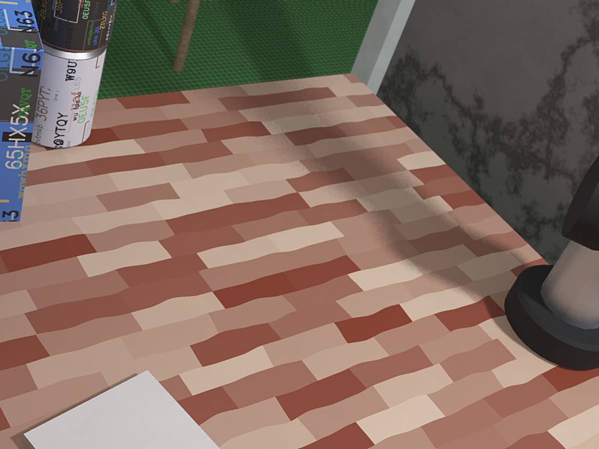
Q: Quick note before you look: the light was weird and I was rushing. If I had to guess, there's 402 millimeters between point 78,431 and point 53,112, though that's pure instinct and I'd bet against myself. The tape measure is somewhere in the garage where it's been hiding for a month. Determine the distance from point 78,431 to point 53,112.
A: 339 millimeters
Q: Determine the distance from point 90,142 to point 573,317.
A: 500 millimeters
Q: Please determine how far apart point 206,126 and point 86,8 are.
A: 234 millimeters
